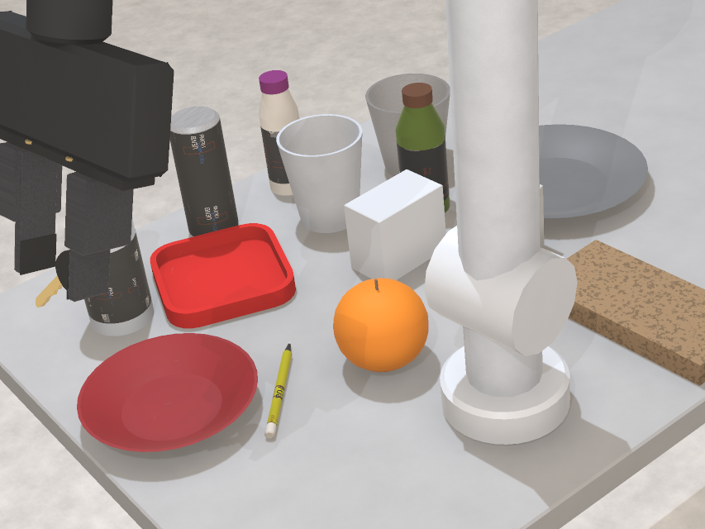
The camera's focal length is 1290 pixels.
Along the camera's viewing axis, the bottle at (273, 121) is 1.353 meters out.
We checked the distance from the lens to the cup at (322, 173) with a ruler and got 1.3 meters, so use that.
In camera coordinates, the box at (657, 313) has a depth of 1.147 meters.
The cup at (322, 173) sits 1.3 meters from the camera.
